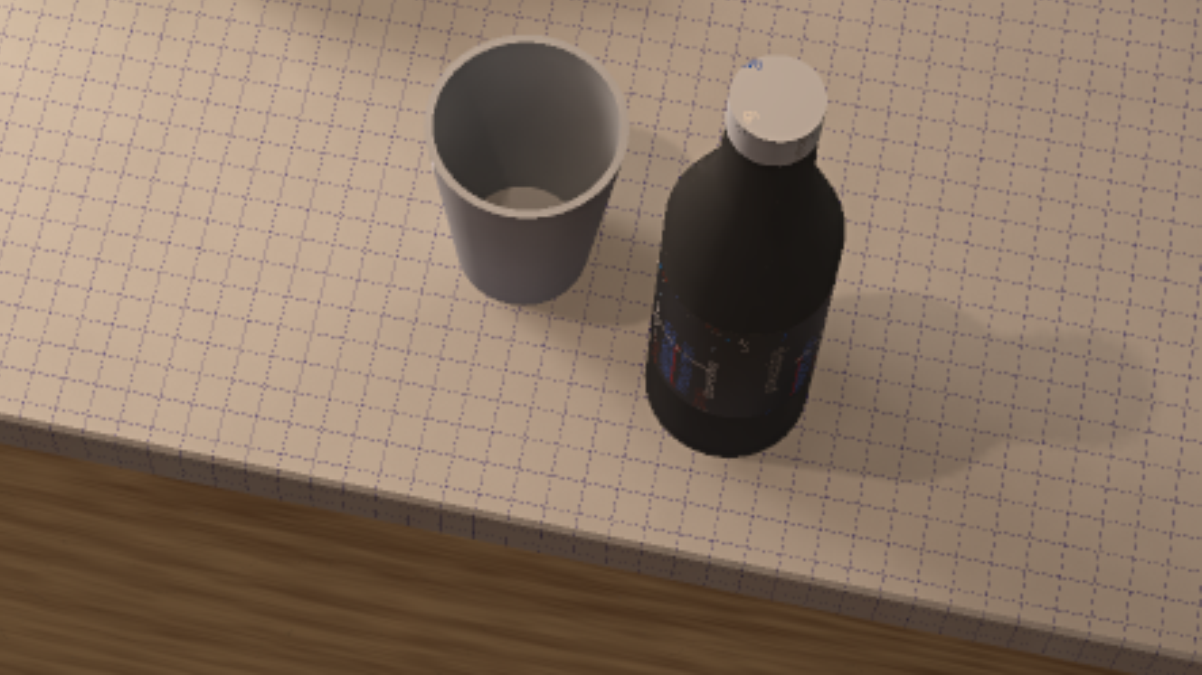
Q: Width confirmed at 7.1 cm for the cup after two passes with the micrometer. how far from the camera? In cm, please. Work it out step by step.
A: True size ~ 7.1 cm (your figure)
Endpoints: (439, 192), (625, 141)
Size in the image = sqrt((625 - 439)**2 + (192 - 141)**2) = 193 px
Focal length ~ 3240 px
Depth = focal length * true size / size in the image = 3240 * 7.1 / 193 = 119.2 cm
